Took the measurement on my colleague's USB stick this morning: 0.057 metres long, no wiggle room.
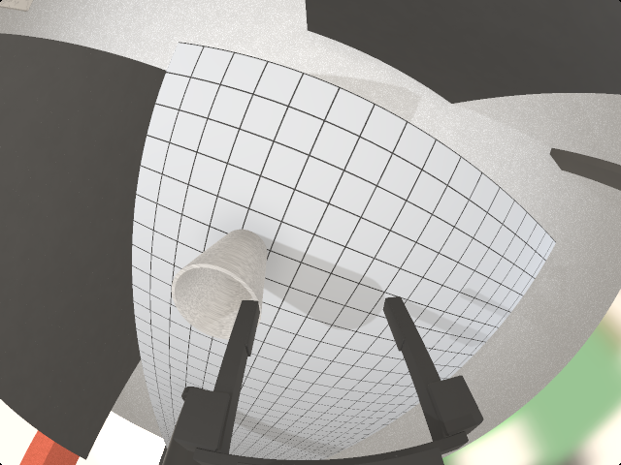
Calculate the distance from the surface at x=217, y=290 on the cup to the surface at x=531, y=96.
About 1.392 metres, straight-line.
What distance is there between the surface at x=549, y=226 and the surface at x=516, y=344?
Somewhere around 1.045 metres.
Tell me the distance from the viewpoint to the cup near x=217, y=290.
I'd say 0.22 metres.
